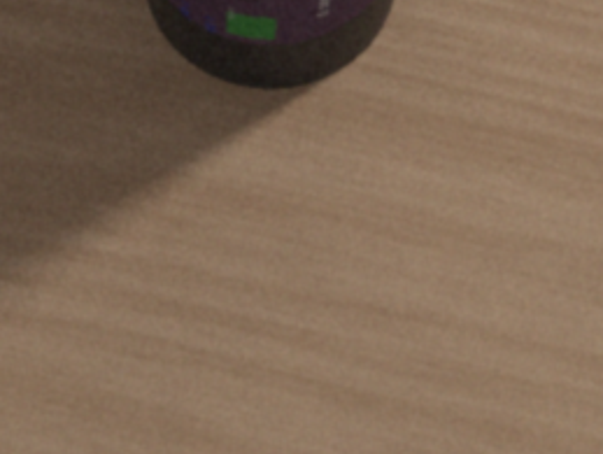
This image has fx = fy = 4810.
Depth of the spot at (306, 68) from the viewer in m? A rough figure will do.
1.6 m.

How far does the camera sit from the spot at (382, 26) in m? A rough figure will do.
1.7 m.

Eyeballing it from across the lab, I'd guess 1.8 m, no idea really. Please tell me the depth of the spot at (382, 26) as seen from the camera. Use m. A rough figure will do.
1.7 m.

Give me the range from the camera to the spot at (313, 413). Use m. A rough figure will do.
1.6 m.

